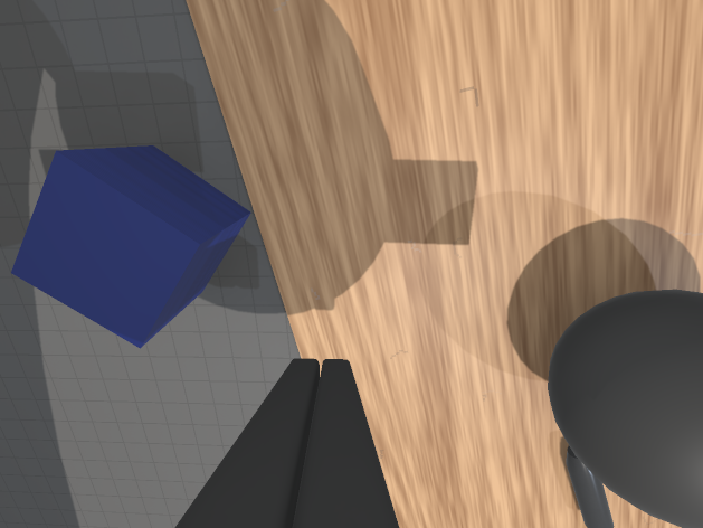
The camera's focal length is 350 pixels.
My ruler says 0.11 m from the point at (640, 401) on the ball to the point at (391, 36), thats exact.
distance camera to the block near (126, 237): 0.086 m
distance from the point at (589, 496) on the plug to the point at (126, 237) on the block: 0.183 m
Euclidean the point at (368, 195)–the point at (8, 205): 0.127 m
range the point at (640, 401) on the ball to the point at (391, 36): 0.11 m
